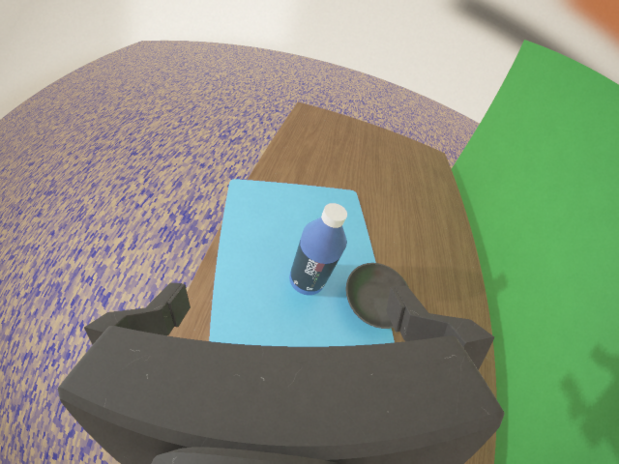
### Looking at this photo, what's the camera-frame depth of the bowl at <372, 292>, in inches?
18.3 inches

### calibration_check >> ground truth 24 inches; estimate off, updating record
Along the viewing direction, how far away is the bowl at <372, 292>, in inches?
24 inches

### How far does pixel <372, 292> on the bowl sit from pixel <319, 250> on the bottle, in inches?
9.3 inches

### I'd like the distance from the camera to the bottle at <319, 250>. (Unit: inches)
17.8 inches

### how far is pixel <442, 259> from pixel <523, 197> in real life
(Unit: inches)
15.8 inches

